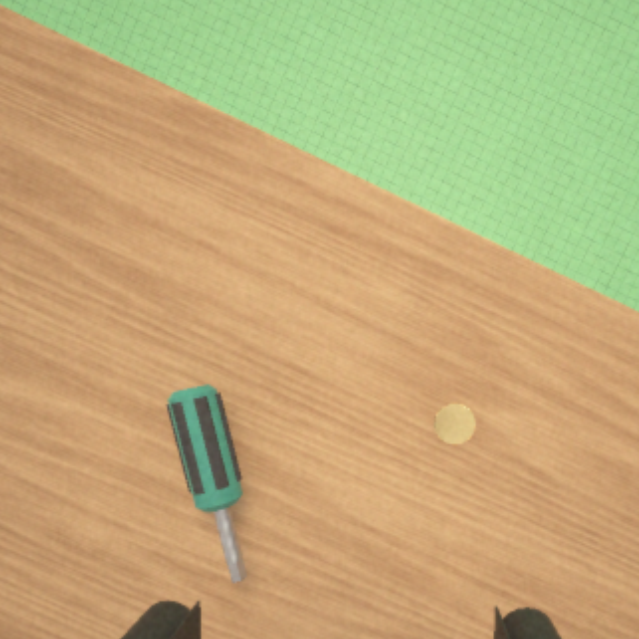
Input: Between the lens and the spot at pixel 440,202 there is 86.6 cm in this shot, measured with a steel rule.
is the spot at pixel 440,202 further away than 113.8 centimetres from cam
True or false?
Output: False
